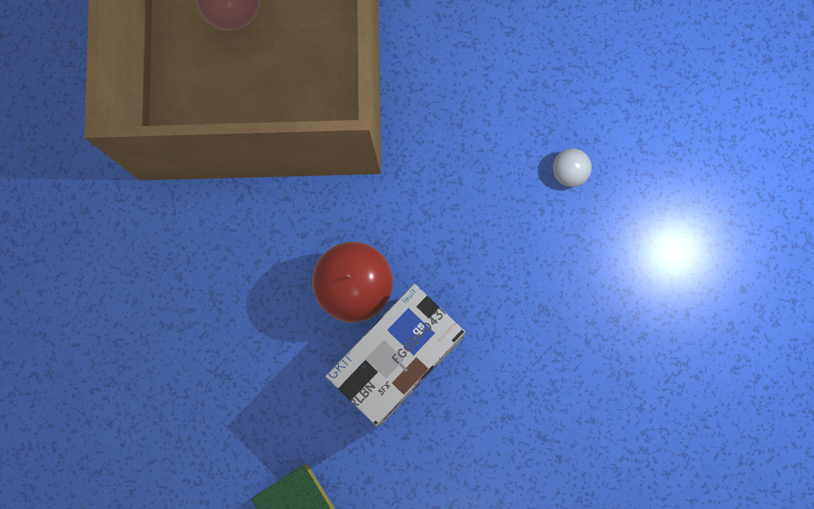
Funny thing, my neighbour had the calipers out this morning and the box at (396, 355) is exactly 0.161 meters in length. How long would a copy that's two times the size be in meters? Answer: 0.322 meters
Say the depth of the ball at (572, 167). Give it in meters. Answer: 1.349 meters
